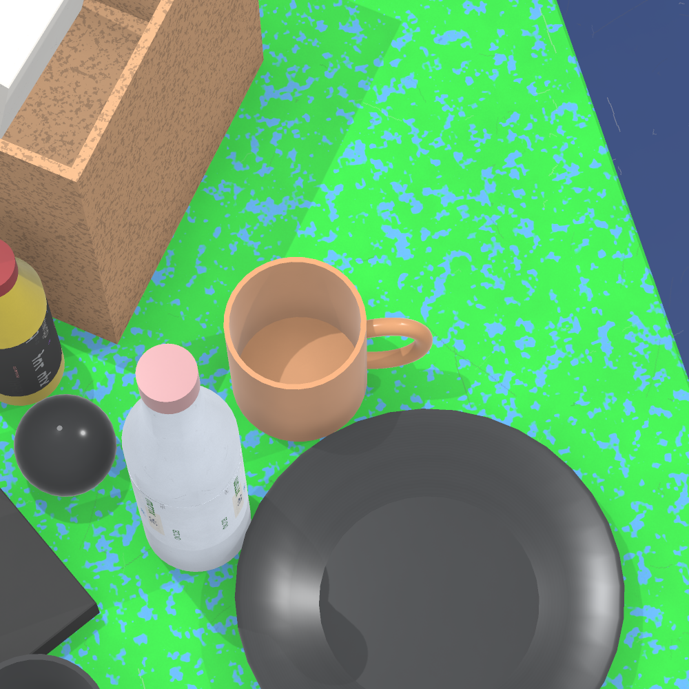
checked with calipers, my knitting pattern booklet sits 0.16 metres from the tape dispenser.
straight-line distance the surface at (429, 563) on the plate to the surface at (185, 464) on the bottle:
0.2 metres
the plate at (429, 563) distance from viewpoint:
1.49 metres
